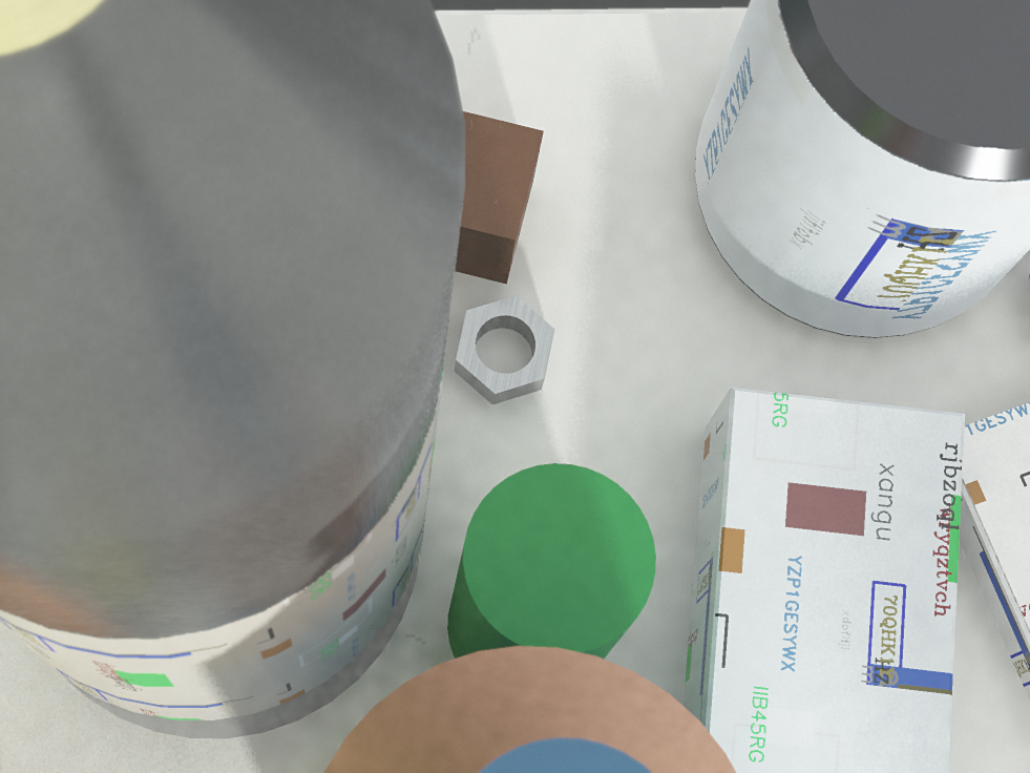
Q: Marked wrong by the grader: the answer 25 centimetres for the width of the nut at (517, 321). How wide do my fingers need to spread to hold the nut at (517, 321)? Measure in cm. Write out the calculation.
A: Depth ~ 46.9 cm
Edge pixels: (460, 340), (548, 358)
Span in the image = sqrt((548 - 460)**2 + (358 - 340)**2) = 90 px
Focal length ~ 2210 px
Physical span = depth * span in the image / focal length = 46.9 * 90 / 2210 = 1.9 cm
